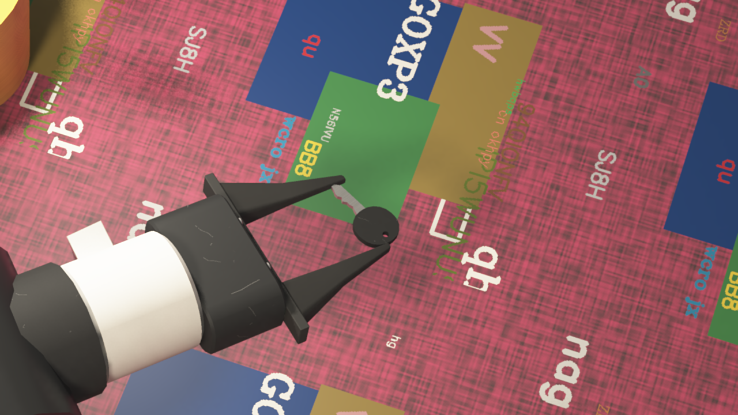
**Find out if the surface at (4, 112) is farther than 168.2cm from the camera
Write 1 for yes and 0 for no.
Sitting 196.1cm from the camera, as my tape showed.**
1

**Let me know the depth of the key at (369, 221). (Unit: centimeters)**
162.4cm

